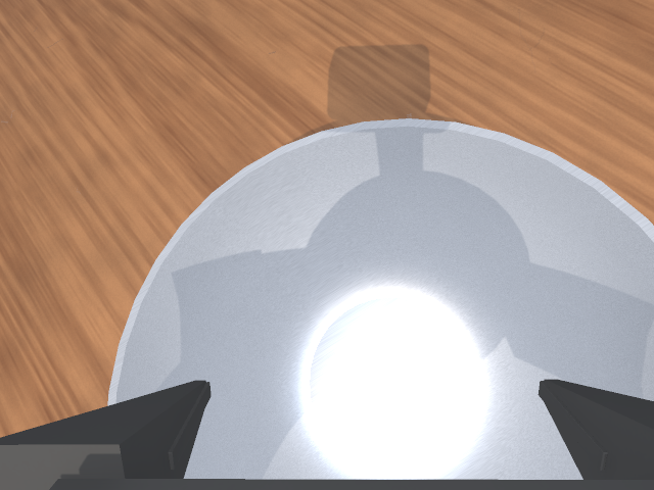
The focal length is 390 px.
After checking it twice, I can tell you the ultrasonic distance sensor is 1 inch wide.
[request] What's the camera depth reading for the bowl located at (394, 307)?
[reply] The distance between the lens and the bowl located at (394, 307) is 6.7 inches.
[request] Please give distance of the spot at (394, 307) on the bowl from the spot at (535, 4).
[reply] In the real scene, the spot at (394, 307) on the bowl and the spot at (535, 4) are separated by 6.9 inches, point to point.
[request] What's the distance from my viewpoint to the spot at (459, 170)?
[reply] The distance between the lens and the spot at (459, 170) is 5.5 inches.
